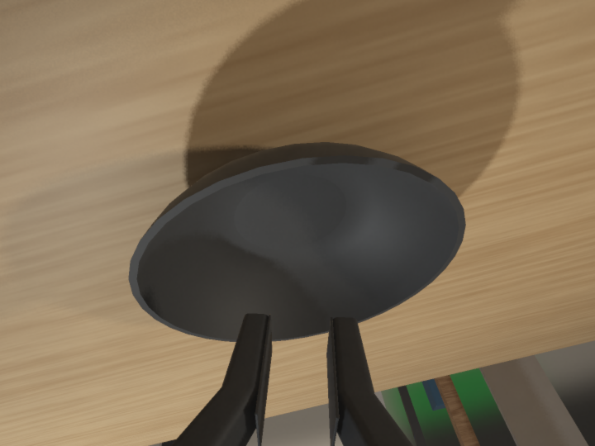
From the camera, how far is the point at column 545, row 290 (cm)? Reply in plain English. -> The camera is separated from the point at column 545, row 290 by 35.8 centimeters.
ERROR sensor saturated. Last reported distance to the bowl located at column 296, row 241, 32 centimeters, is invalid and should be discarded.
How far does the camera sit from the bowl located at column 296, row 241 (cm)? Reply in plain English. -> Measured from the camera, the bowl located at column 296, row 241 is 20.2 centimeters away.
